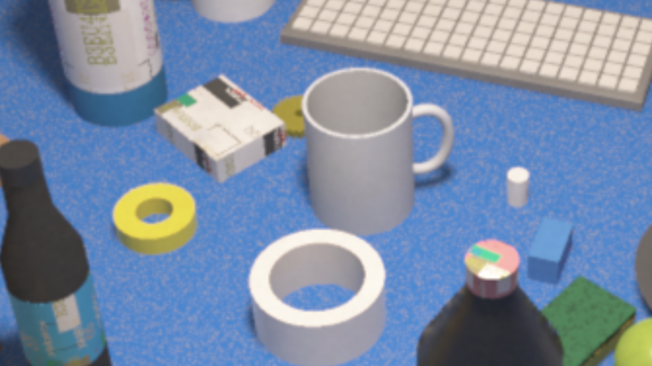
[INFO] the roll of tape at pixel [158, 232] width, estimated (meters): 0.07
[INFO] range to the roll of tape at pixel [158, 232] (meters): 1.3
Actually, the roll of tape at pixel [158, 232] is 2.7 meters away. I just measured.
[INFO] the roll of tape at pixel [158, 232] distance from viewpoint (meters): 2.7
